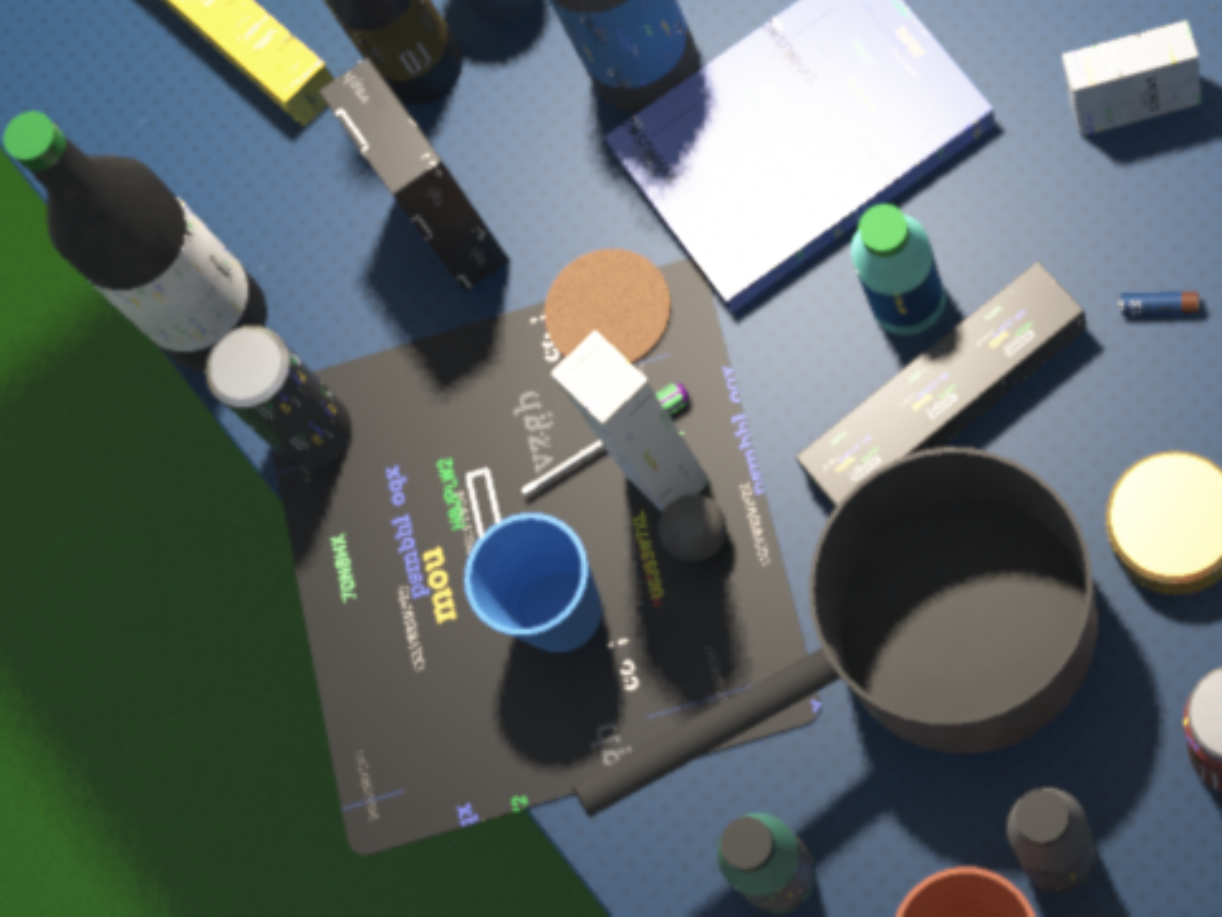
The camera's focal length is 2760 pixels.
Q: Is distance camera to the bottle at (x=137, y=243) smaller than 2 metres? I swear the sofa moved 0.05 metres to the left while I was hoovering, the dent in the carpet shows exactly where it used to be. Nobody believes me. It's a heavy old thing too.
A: Yep
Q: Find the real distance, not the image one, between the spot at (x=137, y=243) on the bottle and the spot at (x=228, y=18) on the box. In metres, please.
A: ~0.27 metres
